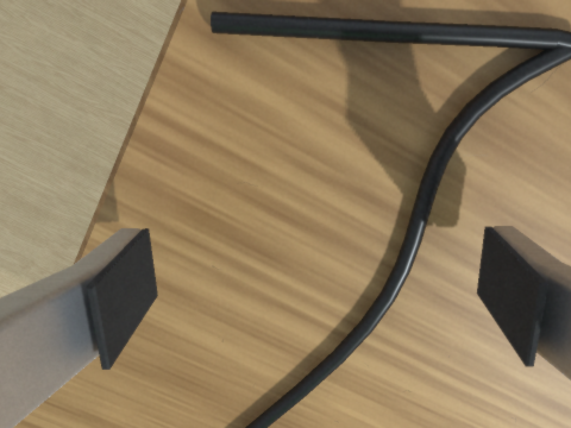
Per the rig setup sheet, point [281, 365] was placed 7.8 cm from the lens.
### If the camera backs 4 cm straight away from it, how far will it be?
Going by the figure you gave, it's 11.8 cm.

